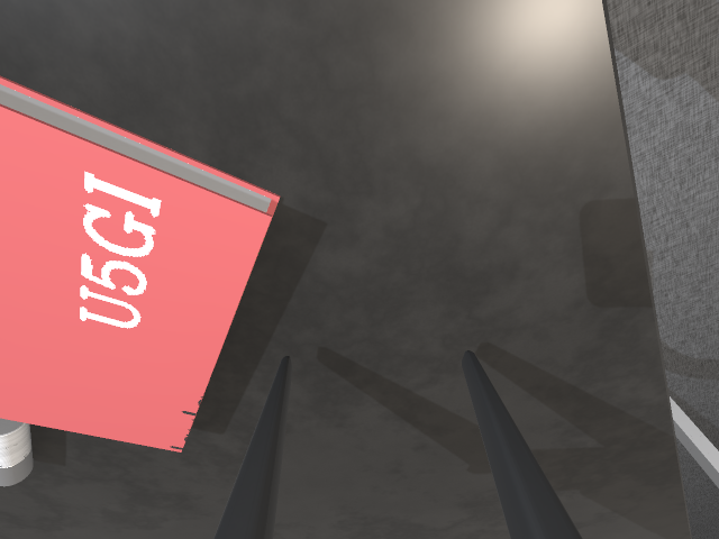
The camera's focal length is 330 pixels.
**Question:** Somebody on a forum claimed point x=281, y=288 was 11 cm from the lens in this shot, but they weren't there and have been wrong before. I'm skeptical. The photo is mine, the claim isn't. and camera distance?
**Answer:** 11.4 cm

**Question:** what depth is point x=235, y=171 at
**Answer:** 9.1 cm

